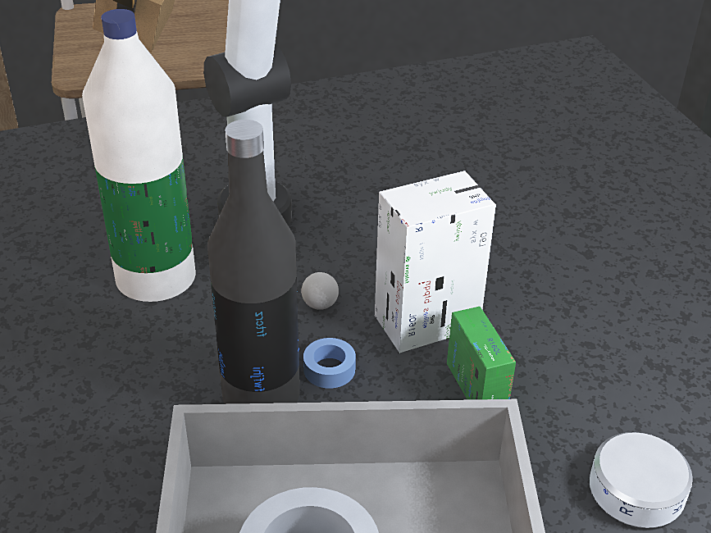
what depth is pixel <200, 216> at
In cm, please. 121 centimetres
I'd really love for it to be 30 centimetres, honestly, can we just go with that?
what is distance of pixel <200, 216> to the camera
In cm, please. 121 centimetres
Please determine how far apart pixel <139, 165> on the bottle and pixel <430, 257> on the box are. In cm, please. 30 centimetres
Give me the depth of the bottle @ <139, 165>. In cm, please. 98 centimetres
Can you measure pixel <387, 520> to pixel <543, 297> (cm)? 35 centimetres
